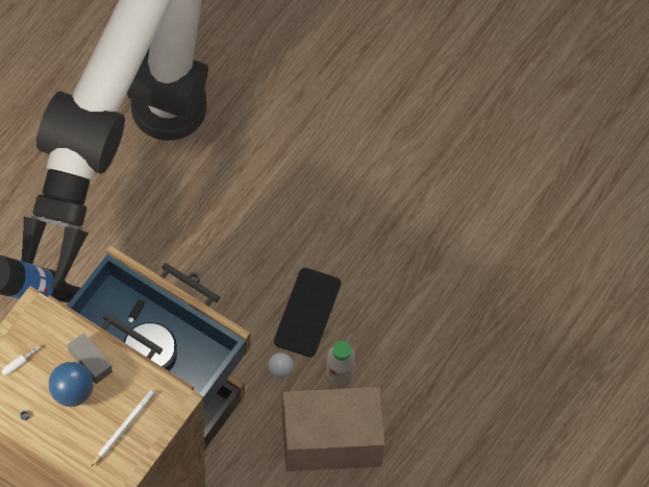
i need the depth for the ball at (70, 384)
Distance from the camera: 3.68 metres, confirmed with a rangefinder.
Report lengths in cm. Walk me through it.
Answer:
Depth = 368.0 cm (as stated)
No estimate is needed, so the answer is 368.0 cm.
